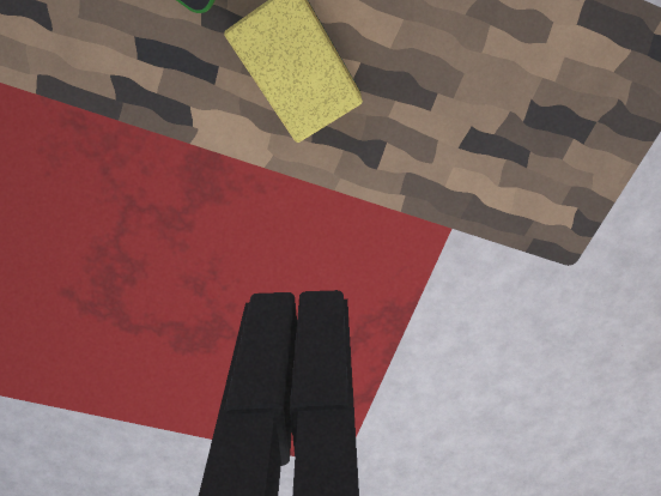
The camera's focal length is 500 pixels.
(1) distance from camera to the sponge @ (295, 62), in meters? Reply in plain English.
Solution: Approximately 0.34 m.
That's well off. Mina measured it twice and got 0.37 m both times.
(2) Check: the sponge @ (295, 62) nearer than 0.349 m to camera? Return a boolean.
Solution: false
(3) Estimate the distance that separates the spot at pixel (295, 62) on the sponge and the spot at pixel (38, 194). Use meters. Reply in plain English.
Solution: I get 0.271 m.
